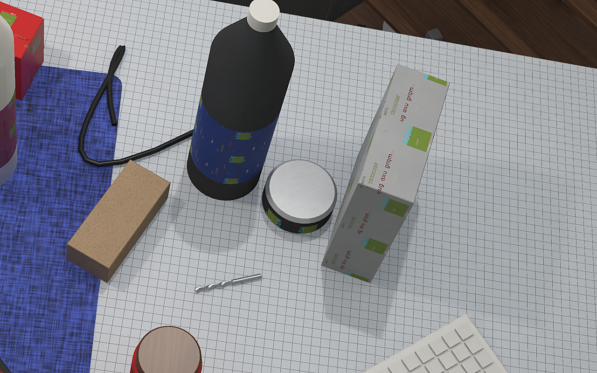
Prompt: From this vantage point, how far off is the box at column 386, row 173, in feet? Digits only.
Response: 4.2

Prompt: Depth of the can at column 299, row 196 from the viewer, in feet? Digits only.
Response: 4.8

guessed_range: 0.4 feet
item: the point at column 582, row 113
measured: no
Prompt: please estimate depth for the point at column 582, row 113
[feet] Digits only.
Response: 5.3

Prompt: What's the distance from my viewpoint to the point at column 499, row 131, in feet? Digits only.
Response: 5.2

